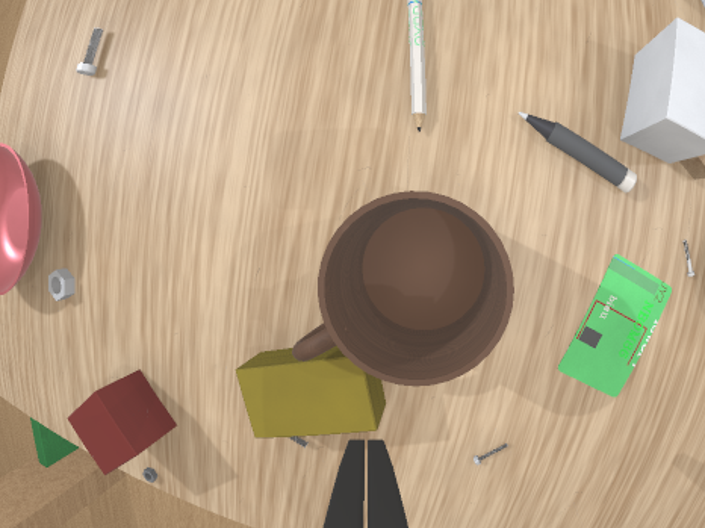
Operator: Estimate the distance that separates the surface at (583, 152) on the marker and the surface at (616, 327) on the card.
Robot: 116 mm.
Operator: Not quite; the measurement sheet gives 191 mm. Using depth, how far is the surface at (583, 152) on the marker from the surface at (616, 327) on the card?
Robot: 191 mm.
